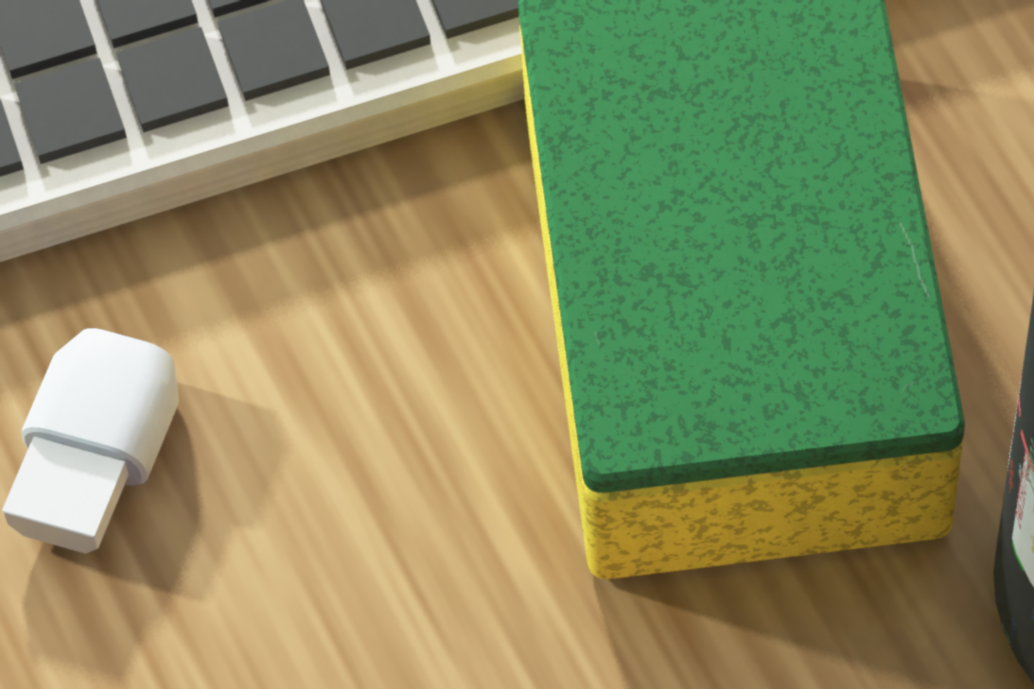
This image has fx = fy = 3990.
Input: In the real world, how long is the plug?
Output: Approximately 39 millimeters.
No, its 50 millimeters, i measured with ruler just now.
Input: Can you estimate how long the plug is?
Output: 50 millimeters.
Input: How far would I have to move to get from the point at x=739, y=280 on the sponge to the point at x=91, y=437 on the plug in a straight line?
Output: Approximately 148 millimeters.
